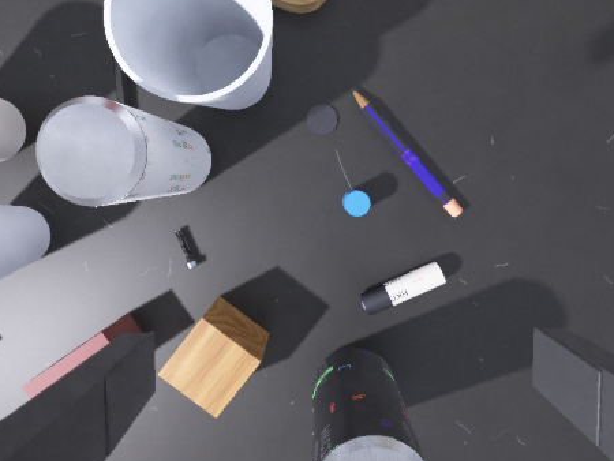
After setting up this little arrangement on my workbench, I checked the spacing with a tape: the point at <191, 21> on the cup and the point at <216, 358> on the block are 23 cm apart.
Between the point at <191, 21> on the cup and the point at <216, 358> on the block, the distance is 23 cm.
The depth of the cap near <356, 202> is 30.6 cm.
